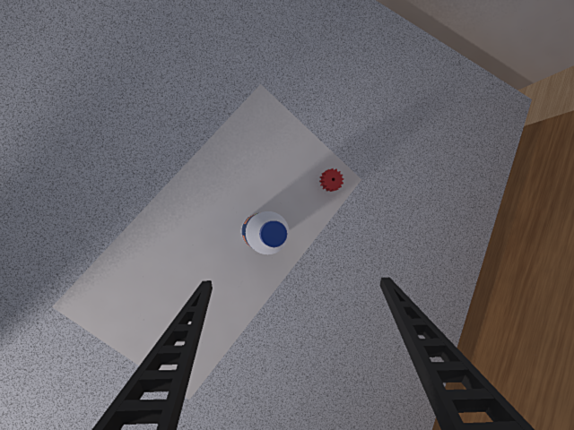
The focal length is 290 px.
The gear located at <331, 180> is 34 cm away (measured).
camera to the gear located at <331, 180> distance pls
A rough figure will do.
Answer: The stated value is 34 cm.
